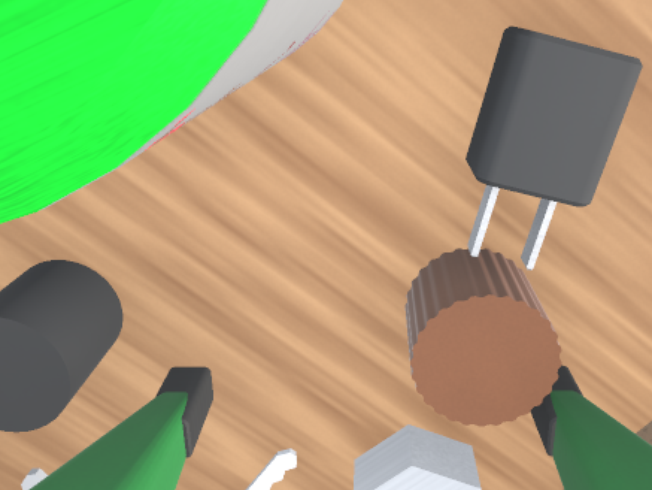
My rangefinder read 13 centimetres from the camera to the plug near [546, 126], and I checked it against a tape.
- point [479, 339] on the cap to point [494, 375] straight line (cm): 1
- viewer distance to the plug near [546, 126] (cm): 13
